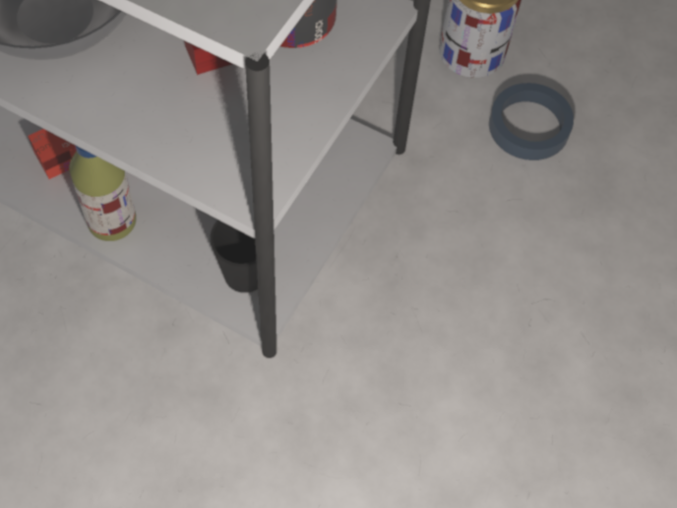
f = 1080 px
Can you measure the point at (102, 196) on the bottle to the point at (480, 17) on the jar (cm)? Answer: about 49.2 cm
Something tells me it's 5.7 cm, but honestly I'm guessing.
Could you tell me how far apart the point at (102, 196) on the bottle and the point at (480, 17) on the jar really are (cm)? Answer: about 49.2 cm
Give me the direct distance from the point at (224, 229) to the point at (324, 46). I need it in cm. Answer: about 23.8 cm
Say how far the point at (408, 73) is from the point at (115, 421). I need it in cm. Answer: about 49.3 cm
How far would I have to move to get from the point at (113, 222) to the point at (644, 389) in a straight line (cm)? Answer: about 60.9 cm
